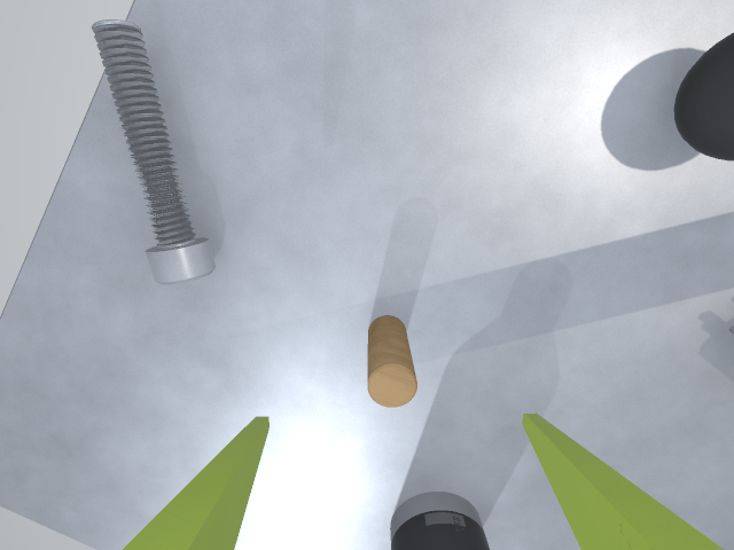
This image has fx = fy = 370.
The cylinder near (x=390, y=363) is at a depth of 6.7in.
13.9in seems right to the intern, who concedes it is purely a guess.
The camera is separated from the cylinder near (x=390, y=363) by 6.7in.
